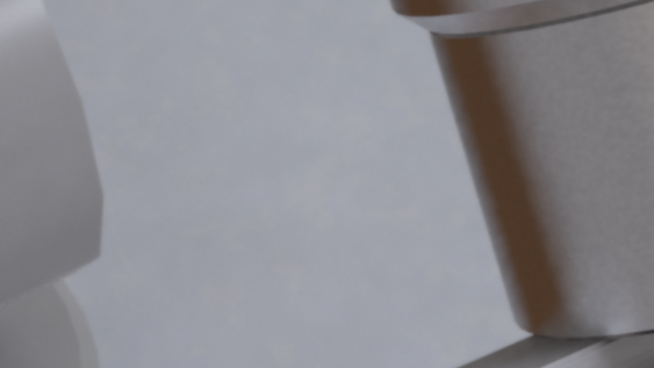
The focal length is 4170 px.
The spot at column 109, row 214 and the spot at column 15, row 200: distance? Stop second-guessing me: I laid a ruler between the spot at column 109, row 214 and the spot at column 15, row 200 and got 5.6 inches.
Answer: The answer is 5.6 inches.
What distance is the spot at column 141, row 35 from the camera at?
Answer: Depth: 36.5 inches.
